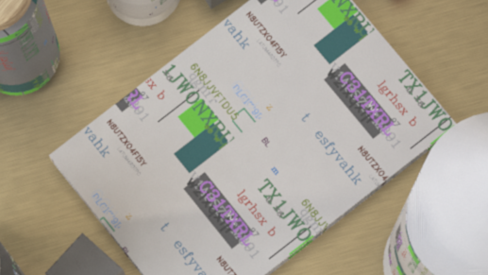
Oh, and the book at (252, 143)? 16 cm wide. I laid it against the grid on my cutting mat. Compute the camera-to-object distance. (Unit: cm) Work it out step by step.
True size = 16.0 cm, as given
Edge pixels: (183, 51), (323, 231)
Apparent size = sqrt((323 - 183)^2 + (231 - 51)^2) = 228 px
Focal length ≈ 1620 px
Depth = focal length * true size / apparent size = 1620 * 16.0 / 228 = 113.7 cm
